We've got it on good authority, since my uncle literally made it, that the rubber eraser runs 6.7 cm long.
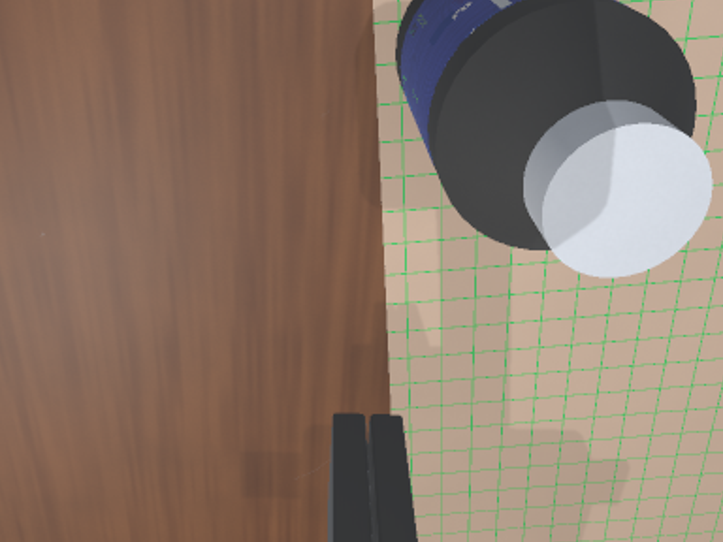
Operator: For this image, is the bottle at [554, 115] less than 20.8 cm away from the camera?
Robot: Yes.
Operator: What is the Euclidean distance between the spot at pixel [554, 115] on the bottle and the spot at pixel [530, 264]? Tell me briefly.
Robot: About 13.9 cm, straight-line.
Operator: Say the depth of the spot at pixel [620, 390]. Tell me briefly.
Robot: Depth: 30.7 cm.
